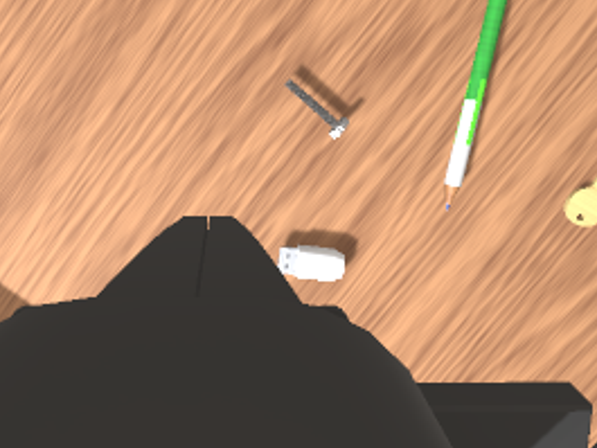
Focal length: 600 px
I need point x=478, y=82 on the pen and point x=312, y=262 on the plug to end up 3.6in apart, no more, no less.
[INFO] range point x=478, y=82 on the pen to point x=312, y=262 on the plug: 4.9in.
